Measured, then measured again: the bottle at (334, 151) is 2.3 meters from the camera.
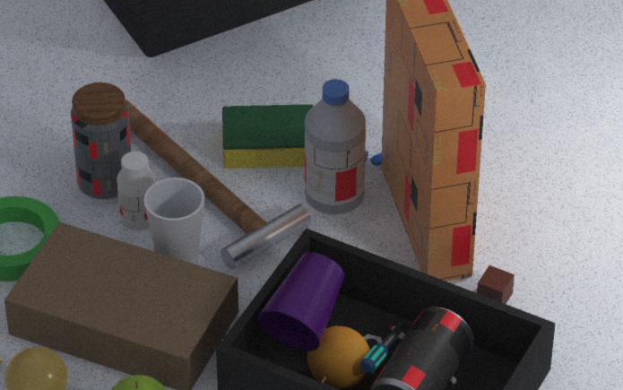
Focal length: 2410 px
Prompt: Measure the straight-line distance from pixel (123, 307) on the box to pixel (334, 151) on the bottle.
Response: Approx. 0.26 meters

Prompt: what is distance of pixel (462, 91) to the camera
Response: Approx. 2.13 meters

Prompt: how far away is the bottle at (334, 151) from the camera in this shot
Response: 2.3 meters

